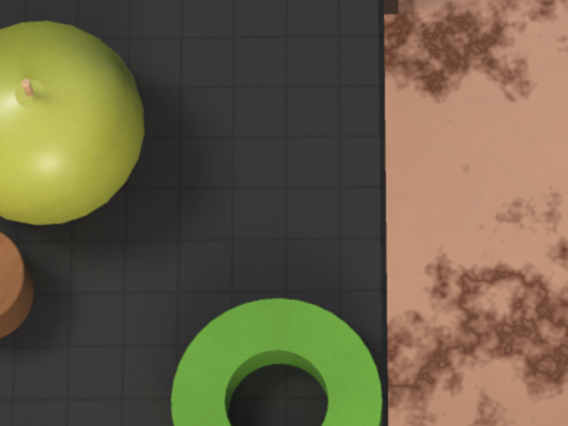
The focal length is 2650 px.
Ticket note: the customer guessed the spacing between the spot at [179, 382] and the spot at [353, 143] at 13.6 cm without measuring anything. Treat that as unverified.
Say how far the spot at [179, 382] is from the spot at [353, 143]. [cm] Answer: 10 cm
